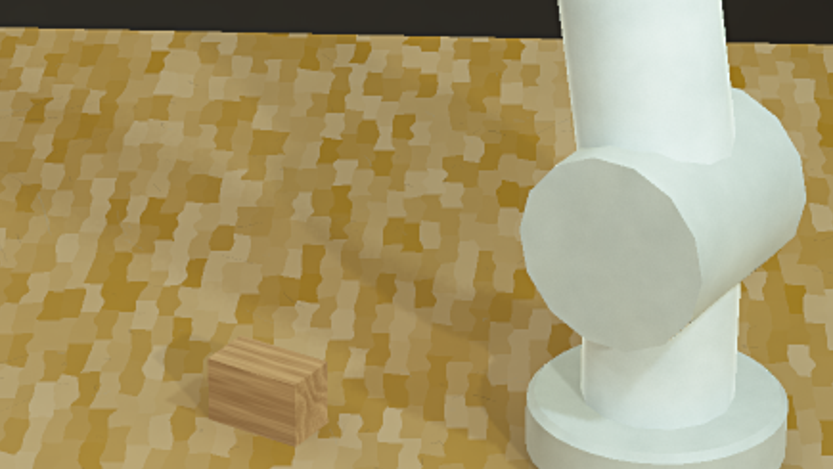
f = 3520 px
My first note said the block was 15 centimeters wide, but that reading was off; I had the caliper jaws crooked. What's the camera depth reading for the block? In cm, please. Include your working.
True size: about 6.6 cm
Opposite edges: (209, 372), (326, 409)
Size in pixels = sqrt((326 - 209)^2 + (409 - 372)^2) = 123 px
Depth = focal length * true size / size in pixels = 3520 * 6.6 / 123 = 188.9 cm
